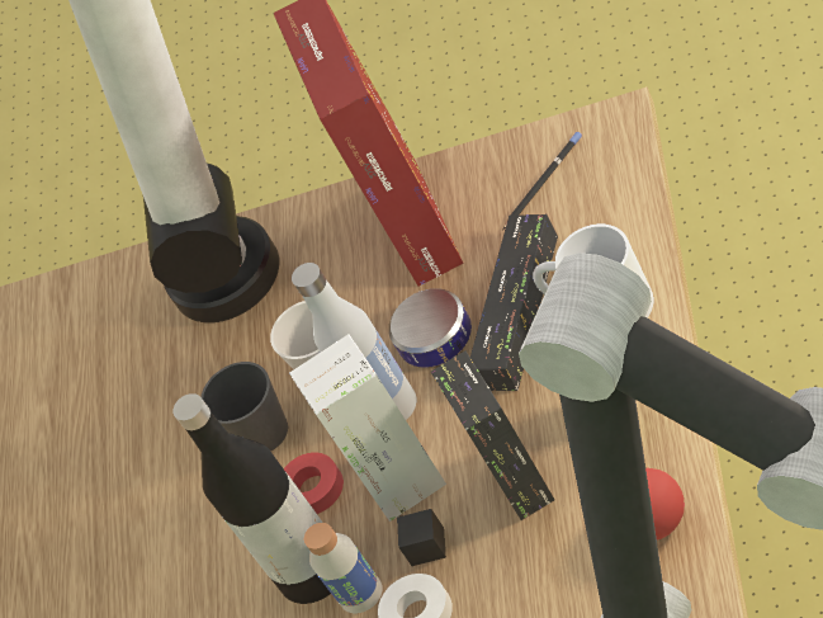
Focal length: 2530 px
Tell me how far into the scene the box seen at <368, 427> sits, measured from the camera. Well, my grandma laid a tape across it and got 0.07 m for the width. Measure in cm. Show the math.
Physical size = 7.0 cm, as given
Opposite edges: (339, 447), (397, 408)
Size in the image = sqrt((397 - 339)^2 + (447 - 408)^2) = 70 px
Distance = focal length * physical size / size in the image = 2530 * 7.0 / 70 = 253.0 cm
